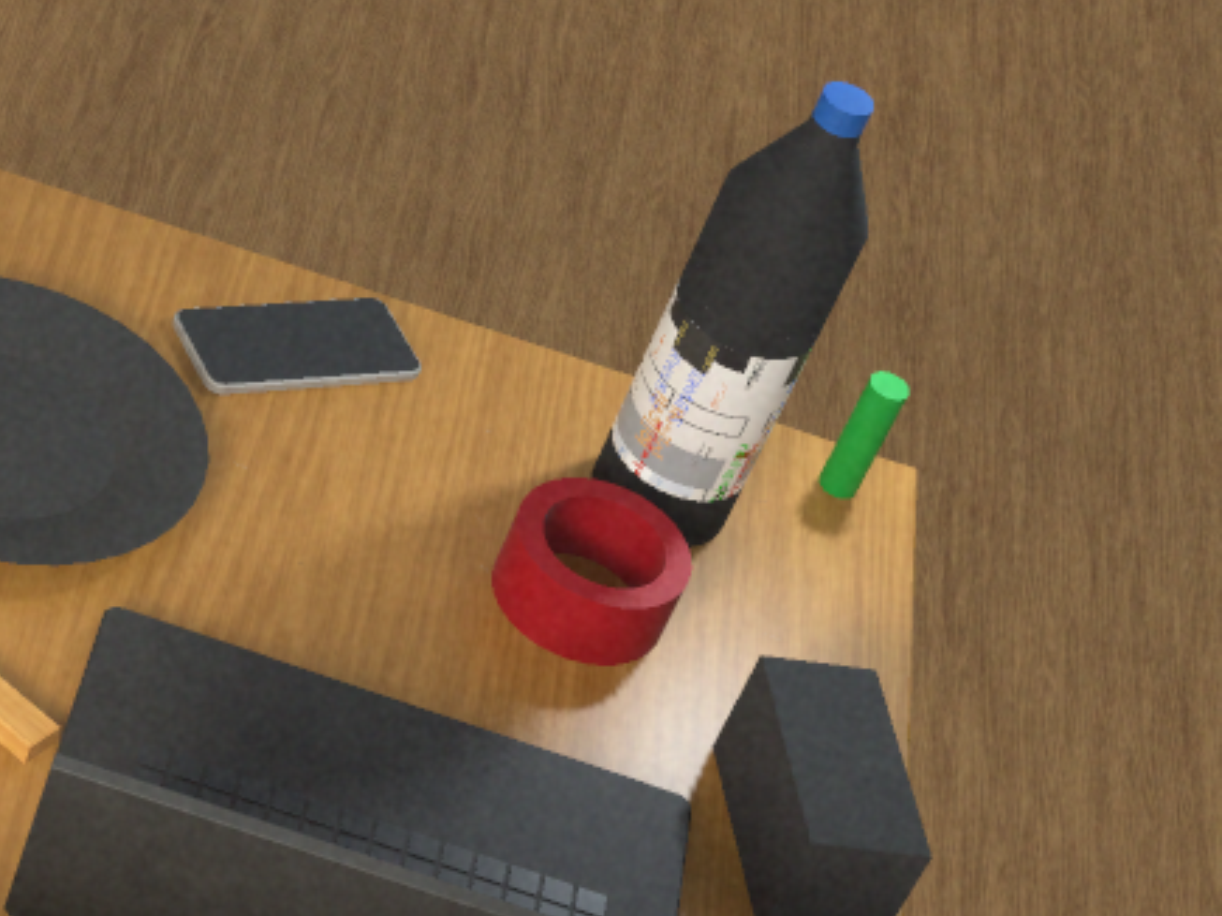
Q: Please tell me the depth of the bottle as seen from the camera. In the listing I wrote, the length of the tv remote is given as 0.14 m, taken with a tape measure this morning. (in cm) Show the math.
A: Actual span ≈ 8.4 cm
Opposite edges: (685, 273), (815, 338)
Span in the image = √((815 − 685)² + (338 − 273)²) = 145 px
Focal length ≈ 3350 px
Distance from the camera = focal length × actual span / span in the image = 3350 × 8.4 / 145 = 194.1 cm
